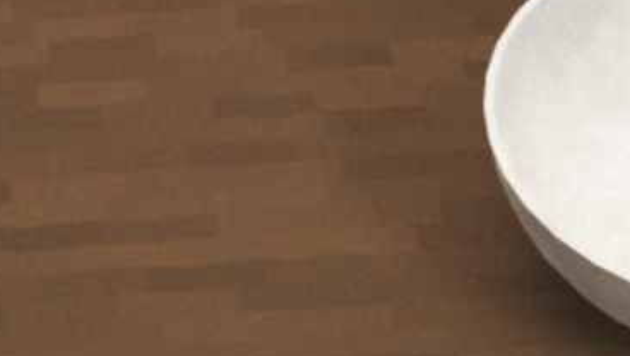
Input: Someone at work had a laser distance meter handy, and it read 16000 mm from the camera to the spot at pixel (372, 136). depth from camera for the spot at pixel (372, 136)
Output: 16000 mm can't be right. It looks like about 1132 mm.
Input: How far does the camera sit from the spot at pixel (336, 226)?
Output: approximately 1099 mm
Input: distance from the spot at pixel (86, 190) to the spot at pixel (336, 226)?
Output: approximately 96 mm
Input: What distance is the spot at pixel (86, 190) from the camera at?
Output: approximately 1112 mm
